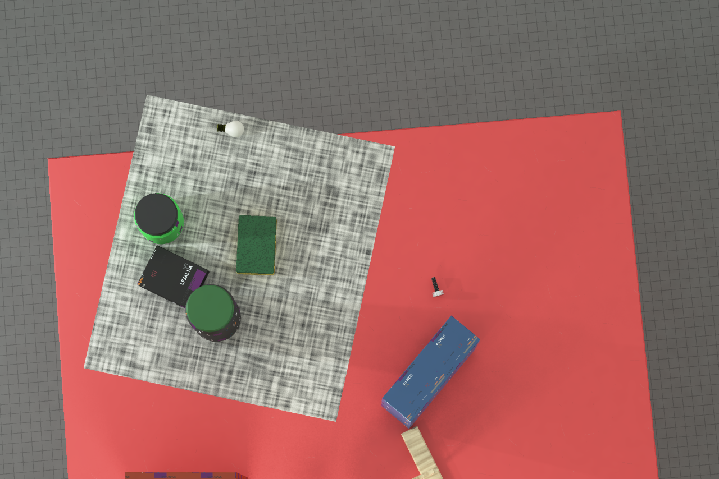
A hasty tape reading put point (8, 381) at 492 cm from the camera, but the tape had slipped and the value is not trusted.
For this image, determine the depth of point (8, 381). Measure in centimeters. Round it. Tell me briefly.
431 cm from the camera.
